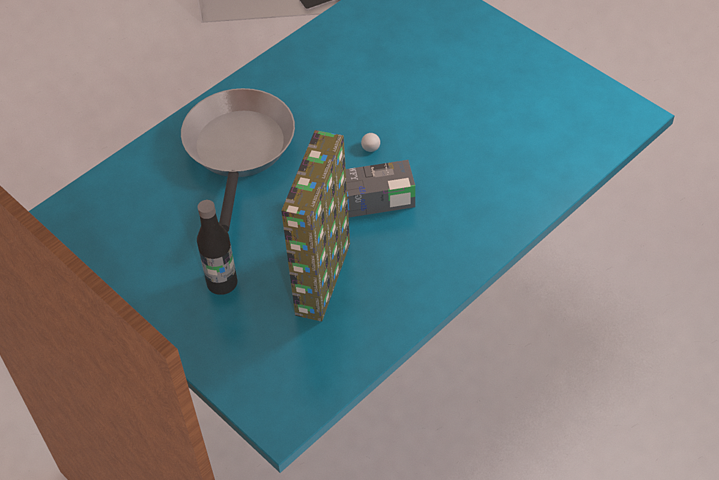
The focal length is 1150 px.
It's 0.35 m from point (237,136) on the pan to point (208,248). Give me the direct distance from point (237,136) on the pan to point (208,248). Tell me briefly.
0.35 m
